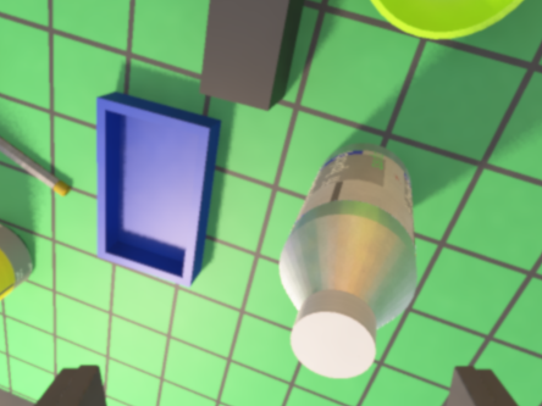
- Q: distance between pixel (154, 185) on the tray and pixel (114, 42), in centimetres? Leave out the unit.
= 10.1
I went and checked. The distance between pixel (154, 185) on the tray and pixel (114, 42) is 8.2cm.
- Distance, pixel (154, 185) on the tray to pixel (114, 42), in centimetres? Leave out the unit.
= 8.2
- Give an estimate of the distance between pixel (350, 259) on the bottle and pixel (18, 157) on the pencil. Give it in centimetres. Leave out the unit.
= 23.3
